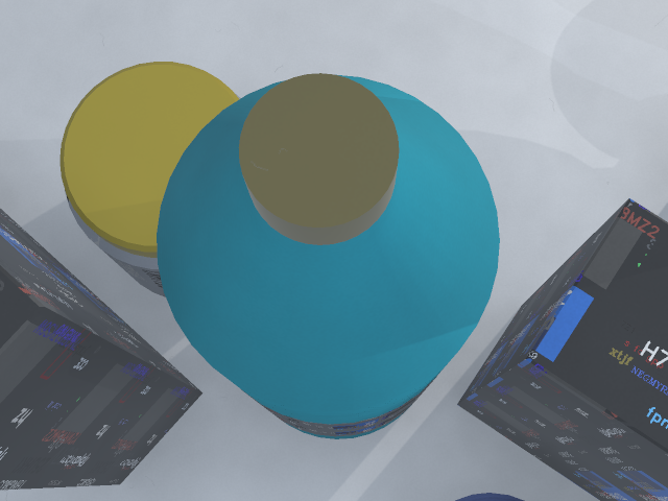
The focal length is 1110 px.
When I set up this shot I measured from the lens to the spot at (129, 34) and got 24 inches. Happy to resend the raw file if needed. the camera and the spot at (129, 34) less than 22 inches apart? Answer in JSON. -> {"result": false}
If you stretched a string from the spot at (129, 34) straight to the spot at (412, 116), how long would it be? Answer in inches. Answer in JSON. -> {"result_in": 13.6}
